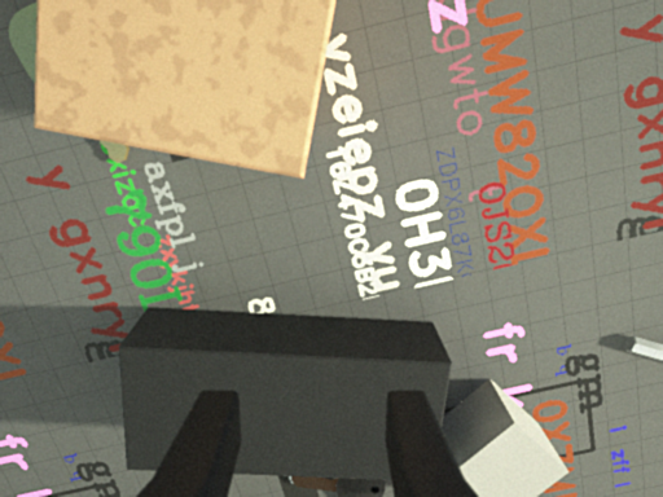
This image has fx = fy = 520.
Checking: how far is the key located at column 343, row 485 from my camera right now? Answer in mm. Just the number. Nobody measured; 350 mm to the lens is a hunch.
227
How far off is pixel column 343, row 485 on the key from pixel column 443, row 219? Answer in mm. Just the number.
124
